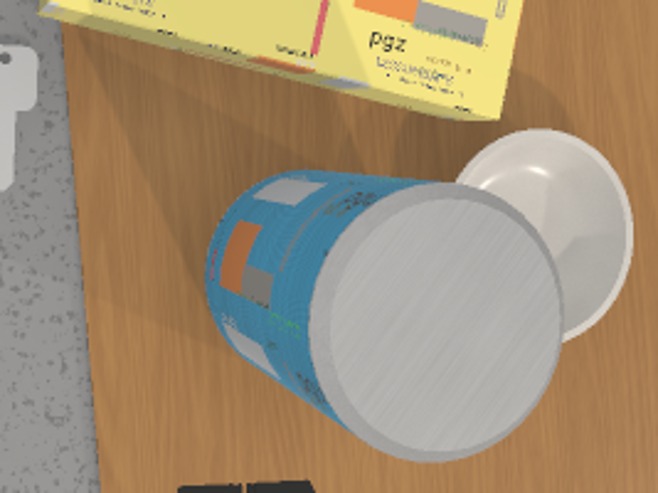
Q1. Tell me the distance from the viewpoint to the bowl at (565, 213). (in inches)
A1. Around 16.6 inches.

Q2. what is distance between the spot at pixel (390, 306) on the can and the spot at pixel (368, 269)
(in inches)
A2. I get 0.5 inches.

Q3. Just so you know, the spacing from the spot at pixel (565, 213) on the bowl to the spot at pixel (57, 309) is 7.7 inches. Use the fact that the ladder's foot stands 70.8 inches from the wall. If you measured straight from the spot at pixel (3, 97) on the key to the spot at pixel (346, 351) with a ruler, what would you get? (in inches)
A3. It comes to 5.9 inches.

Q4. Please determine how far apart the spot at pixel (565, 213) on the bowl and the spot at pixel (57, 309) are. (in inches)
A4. I get 7.7 inches.

